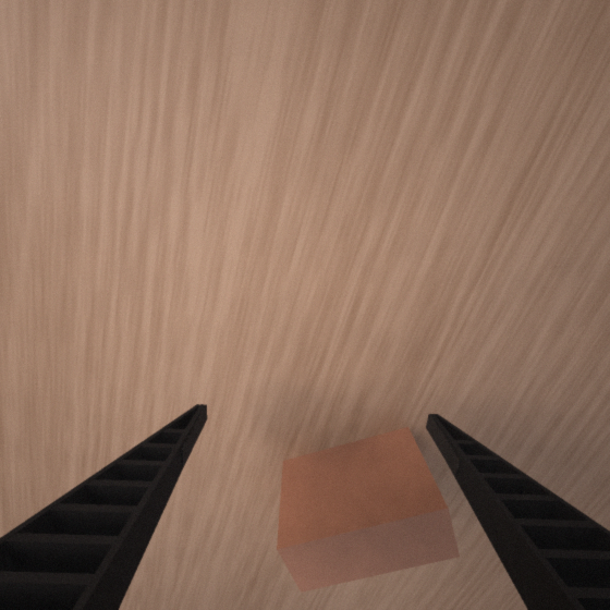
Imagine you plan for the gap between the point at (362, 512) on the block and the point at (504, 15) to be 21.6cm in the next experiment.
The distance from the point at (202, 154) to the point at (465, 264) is 11.9cm.
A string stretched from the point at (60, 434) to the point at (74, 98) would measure 16.1cm.
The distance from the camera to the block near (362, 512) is 12.1cm.
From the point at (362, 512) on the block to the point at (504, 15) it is 19.5cm.
